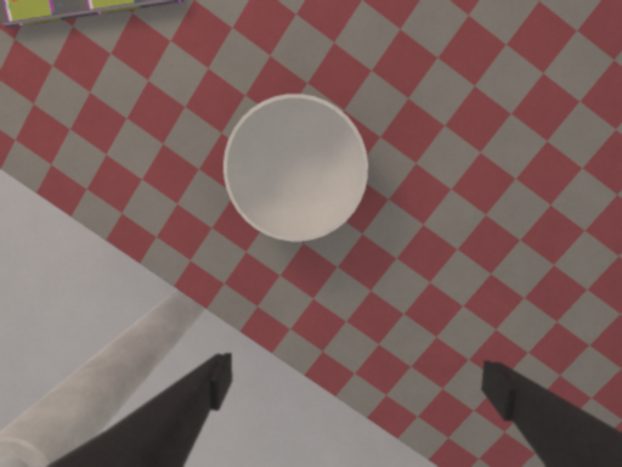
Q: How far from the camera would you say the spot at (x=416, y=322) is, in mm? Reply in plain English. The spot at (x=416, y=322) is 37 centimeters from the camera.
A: You said it's 370mm.
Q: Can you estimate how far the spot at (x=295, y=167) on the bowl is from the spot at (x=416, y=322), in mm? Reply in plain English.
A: I get 193mm.
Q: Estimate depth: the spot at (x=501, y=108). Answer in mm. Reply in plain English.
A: The depth is 328mm.
